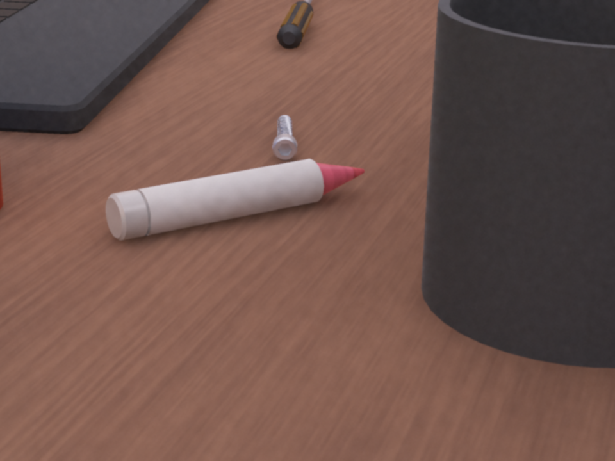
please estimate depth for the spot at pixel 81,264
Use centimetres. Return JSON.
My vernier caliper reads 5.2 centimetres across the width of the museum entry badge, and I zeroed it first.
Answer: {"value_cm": 36}
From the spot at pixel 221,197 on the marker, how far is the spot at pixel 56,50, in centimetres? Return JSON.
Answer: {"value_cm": 20.7}
